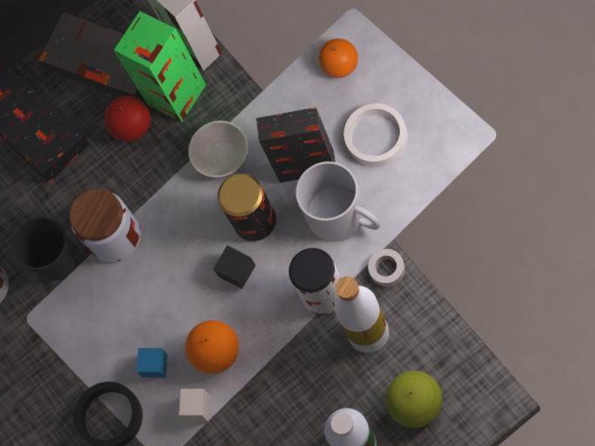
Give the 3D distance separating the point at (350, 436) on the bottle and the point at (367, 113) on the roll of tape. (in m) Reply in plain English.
Somewhere around 0.53 m.
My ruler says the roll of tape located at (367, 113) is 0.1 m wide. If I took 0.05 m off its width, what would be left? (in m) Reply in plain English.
That comes to 0.05 m.
